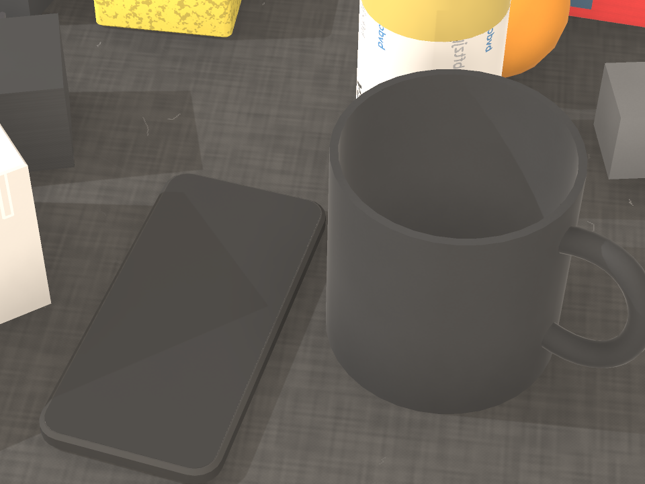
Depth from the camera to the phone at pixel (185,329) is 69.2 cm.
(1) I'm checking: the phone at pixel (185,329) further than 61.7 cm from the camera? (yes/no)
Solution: yes
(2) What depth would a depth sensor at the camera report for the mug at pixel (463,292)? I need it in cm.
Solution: 61.7 cm
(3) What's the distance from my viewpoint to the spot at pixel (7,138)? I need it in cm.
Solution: 66.1 cm
